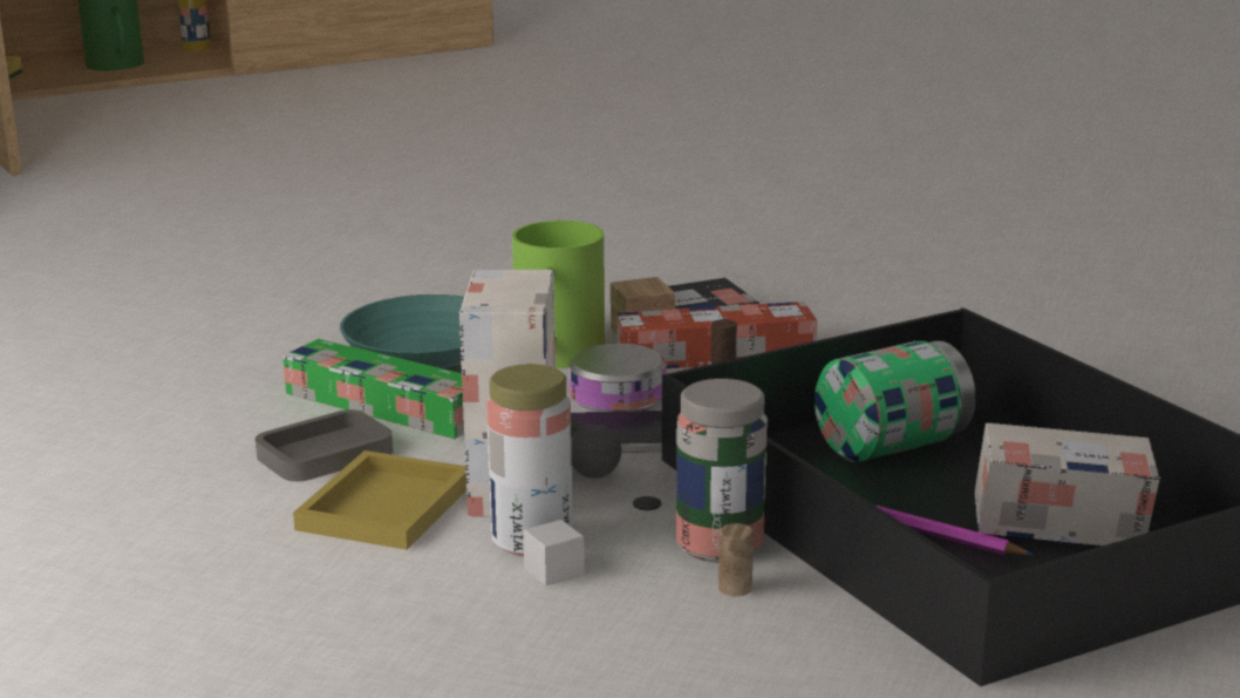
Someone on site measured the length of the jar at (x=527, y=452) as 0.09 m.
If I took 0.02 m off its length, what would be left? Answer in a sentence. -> Going by the figure you gave, it's 0.07 m.
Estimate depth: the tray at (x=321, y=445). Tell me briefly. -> 1.2 m from the camera.
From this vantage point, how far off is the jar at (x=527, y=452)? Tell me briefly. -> Depth: 1.02 m.
